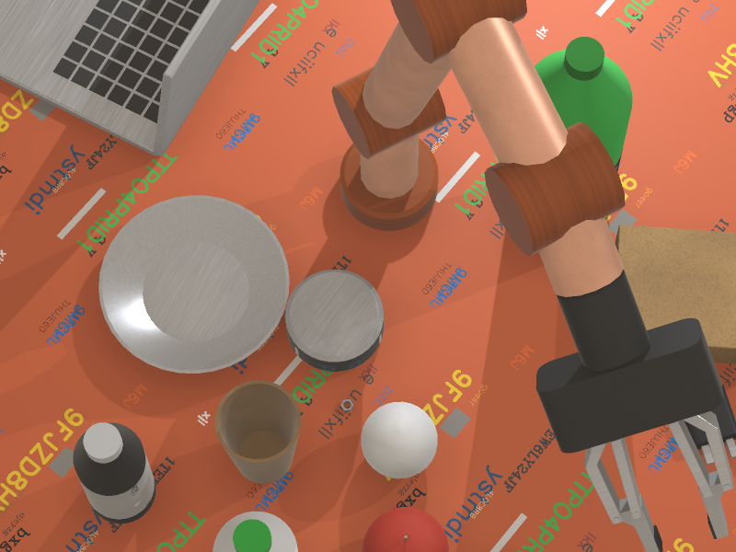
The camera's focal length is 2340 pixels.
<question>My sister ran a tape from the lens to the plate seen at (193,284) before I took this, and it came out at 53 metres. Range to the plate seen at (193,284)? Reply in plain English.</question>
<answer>I think there's been a mix-up: it looks like 2.06 metres, not 53 metres.</answer>
